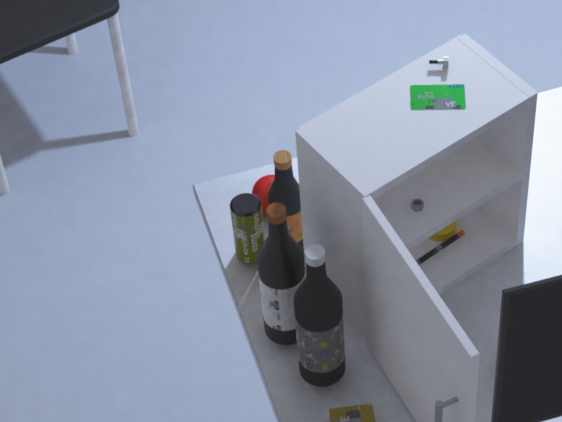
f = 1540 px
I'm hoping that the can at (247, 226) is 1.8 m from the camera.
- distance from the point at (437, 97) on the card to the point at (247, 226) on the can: 0.4 m.
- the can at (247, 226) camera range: 2.6 m.
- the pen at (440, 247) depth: 2.7 m.
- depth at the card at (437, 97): 2.4 m.
